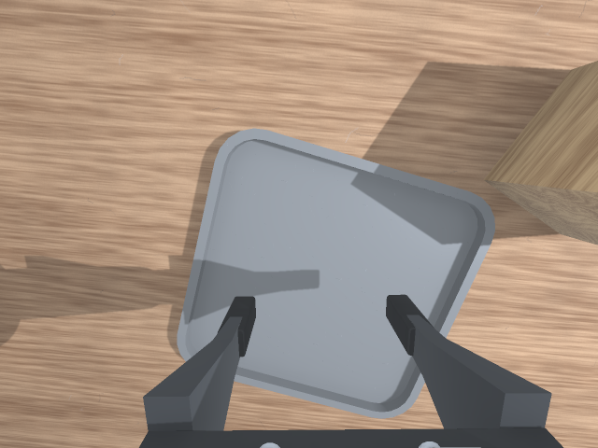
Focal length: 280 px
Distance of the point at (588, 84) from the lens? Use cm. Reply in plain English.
Its depth is about 13.6 centimeters.
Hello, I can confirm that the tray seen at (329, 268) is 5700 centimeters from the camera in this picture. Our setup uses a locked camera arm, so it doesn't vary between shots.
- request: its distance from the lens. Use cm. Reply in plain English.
Roughly 18 centimeters. The 5700 centimeters figure must have the wrong number or unit.
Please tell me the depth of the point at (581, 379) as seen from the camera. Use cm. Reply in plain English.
The depth is 19.8 centimeters.
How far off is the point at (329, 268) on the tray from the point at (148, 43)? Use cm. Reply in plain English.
Approximately 17 centimeters.
